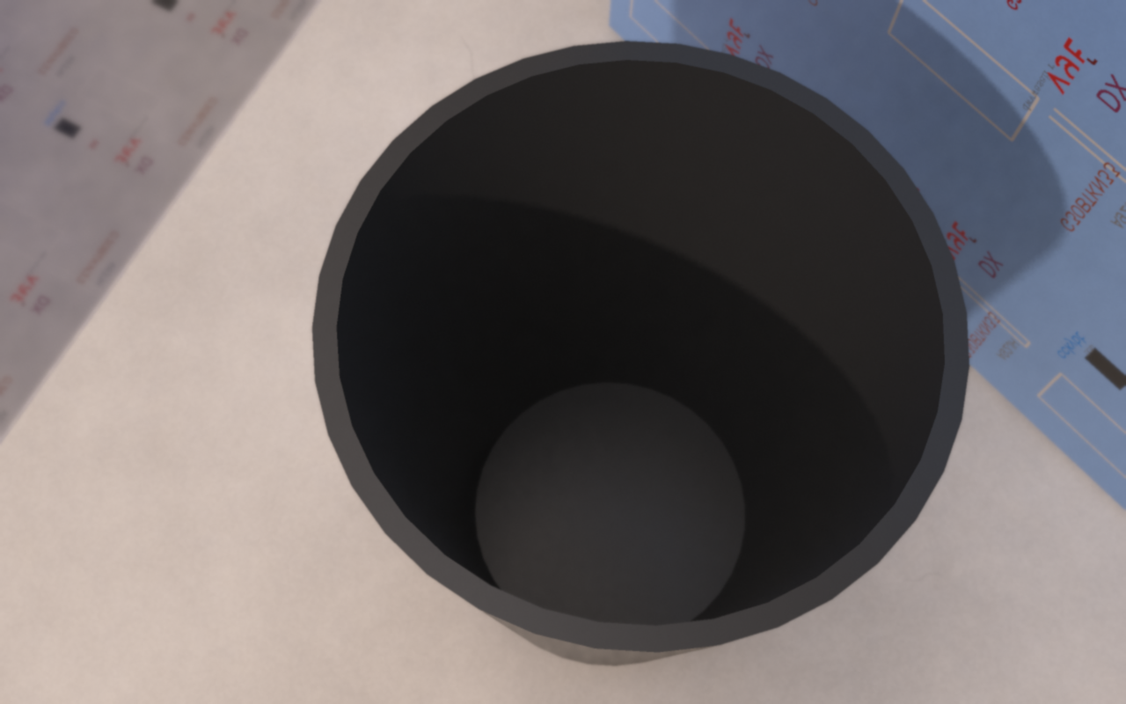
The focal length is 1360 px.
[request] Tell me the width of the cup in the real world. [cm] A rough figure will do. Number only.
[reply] 8
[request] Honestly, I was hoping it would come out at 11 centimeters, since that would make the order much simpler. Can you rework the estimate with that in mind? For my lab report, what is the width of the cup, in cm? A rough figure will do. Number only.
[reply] 8
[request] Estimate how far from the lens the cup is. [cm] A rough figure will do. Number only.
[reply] 25
